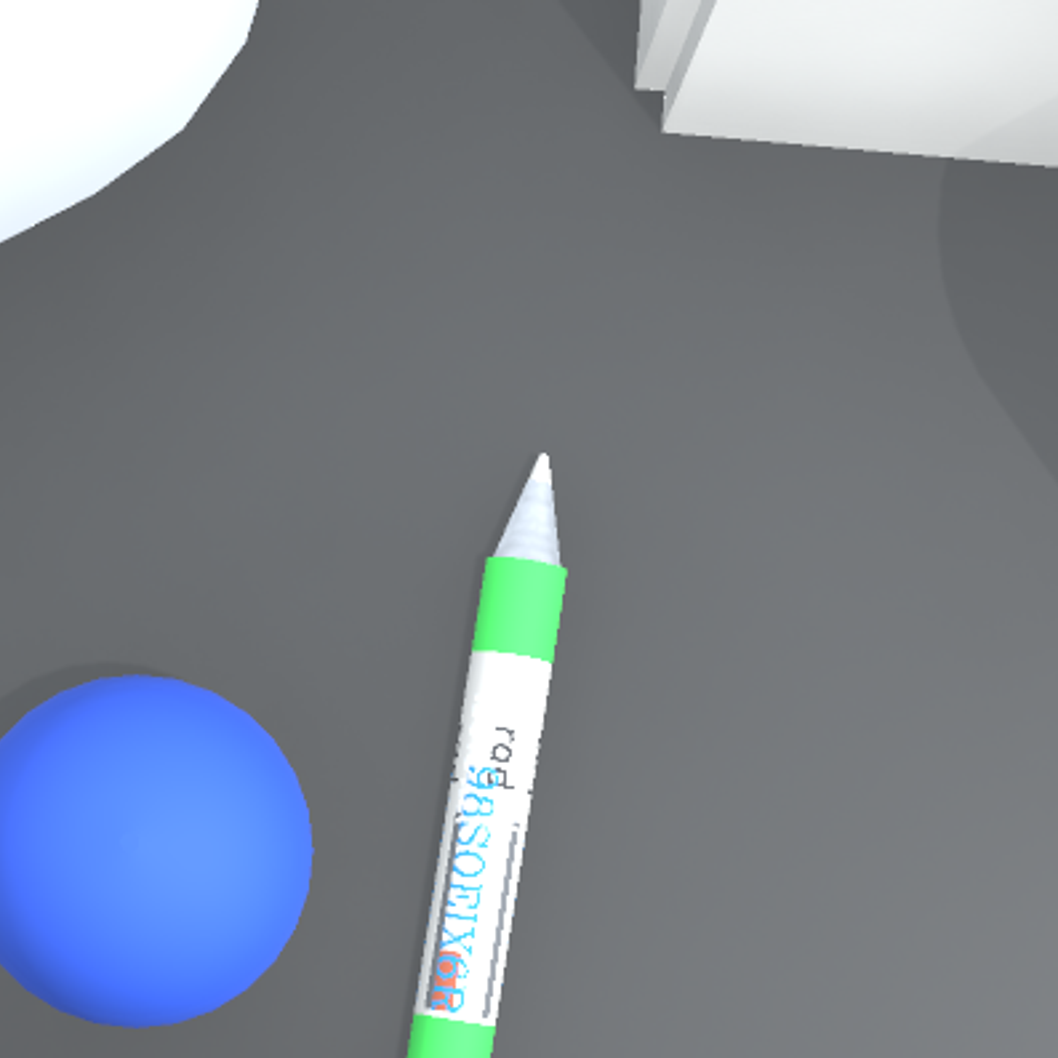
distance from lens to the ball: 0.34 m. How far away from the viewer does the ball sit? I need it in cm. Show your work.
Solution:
Depth = 34.0 cm (as stated)
Answer: 34.0 cm
